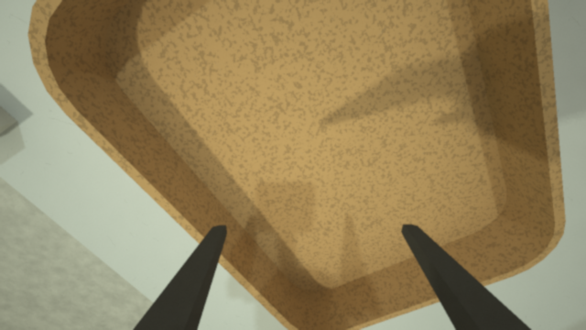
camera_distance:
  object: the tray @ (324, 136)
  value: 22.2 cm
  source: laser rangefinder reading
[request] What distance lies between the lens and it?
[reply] 22.2 cm
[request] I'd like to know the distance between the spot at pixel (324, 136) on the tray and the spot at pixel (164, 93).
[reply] 13.6 cm
